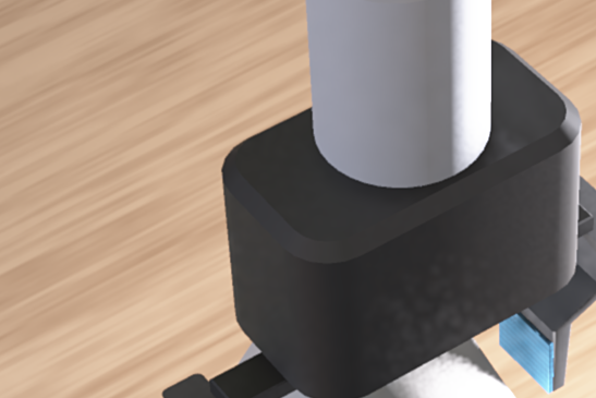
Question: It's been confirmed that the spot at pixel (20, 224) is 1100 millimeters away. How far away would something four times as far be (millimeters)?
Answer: Going by the figure you gave, it's 4400 millimeters.

